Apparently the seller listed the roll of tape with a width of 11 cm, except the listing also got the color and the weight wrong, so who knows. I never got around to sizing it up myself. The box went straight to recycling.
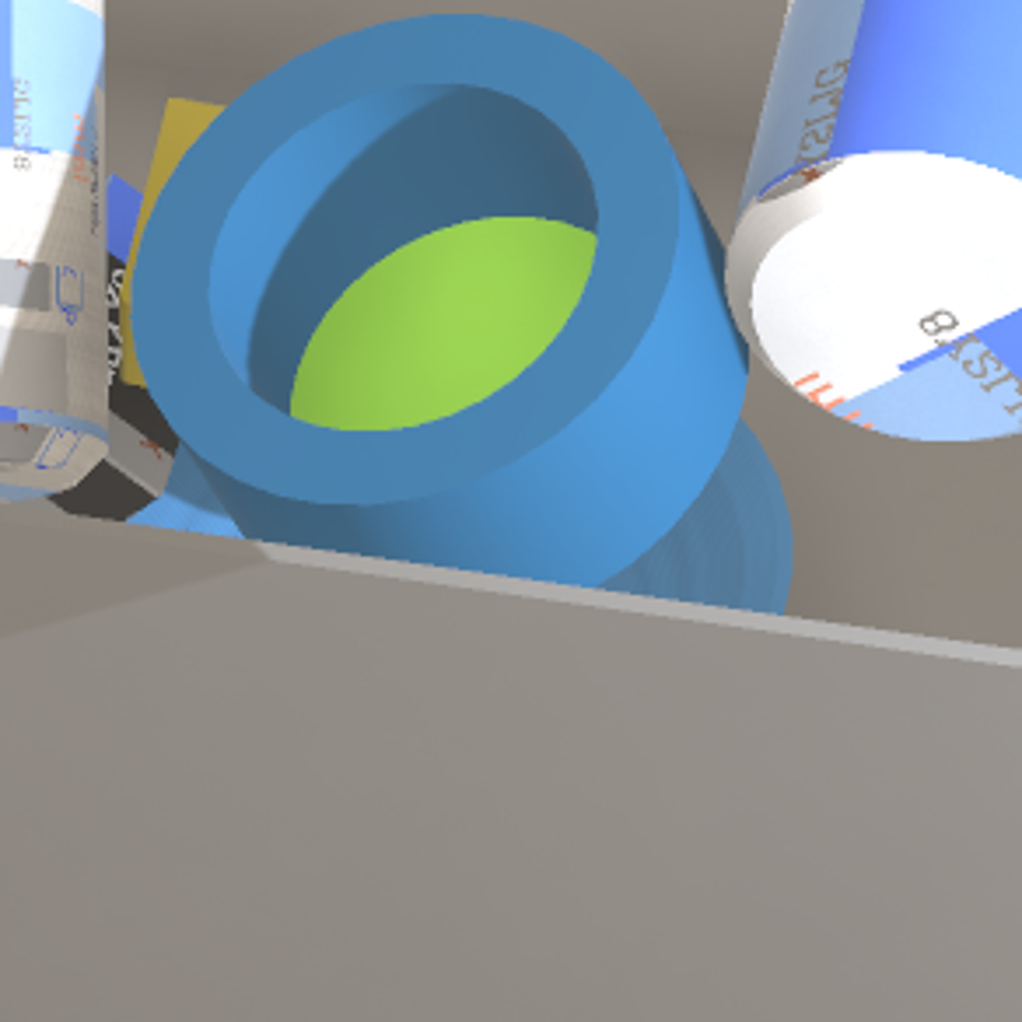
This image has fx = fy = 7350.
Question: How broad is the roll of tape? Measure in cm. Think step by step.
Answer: Depth ≈ 137.8 cm
Edge pixels: (141, 245), (737, 330)
Size in pixels = √((737 − 141)² + (330 − 245)²) = 602 px
Real size = depth × size in pixels ÷ focal length = 137.8 × 602 ÷ 7350 = 11.3 cm
